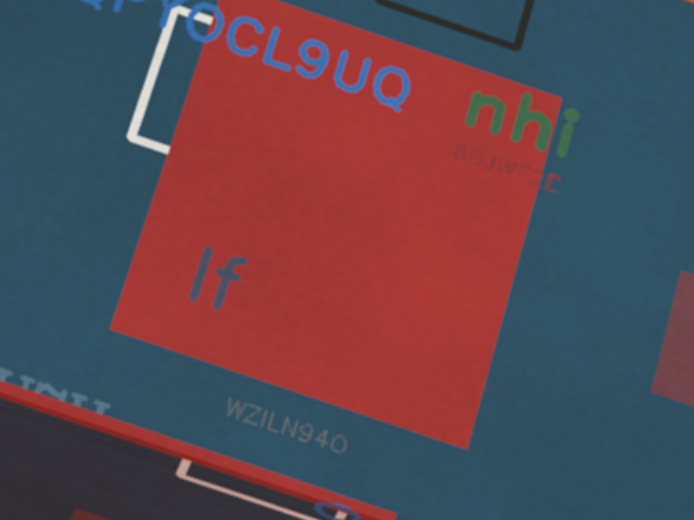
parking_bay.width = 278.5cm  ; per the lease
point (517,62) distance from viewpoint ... 33.9cm
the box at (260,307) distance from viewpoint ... 32cm
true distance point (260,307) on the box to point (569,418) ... 3.2cm
